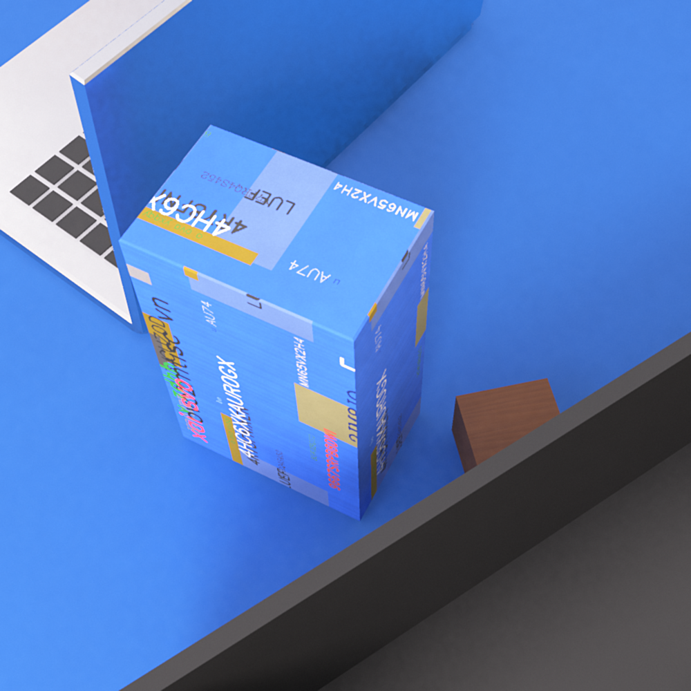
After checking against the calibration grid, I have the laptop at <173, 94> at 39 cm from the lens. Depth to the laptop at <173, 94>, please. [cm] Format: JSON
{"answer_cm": 39}

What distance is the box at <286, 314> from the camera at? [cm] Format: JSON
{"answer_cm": 33.2}

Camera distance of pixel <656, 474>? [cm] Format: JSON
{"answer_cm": 44.9}

